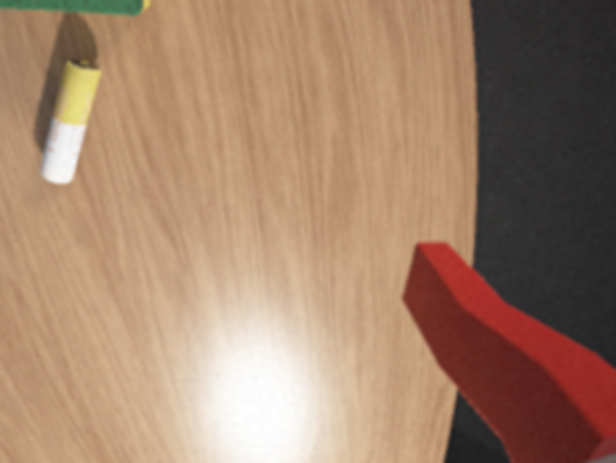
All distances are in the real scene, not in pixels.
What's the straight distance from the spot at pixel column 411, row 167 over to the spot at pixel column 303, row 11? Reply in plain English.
About 8.8 centimetres apart.
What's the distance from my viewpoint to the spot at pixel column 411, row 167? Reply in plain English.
Somewhere near 24.3 centimetres.
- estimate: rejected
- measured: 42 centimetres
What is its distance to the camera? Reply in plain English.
According to the information above, 42 centimetres.
